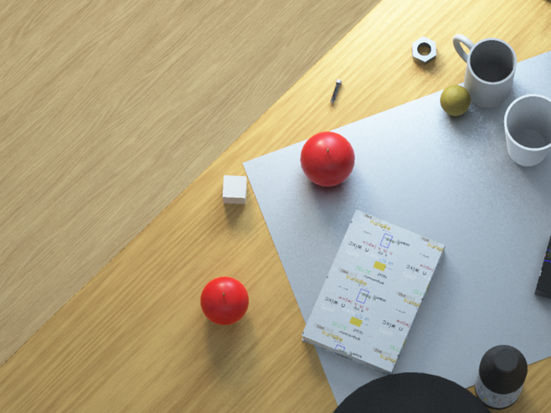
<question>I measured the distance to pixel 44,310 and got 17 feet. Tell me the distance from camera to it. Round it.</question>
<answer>17 feet.</answer>
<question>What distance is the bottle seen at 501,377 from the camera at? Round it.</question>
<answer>Approximately 13 feet.</answer>
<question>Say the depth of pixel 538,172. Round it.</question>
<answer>Approximately 14 feet.</answer>
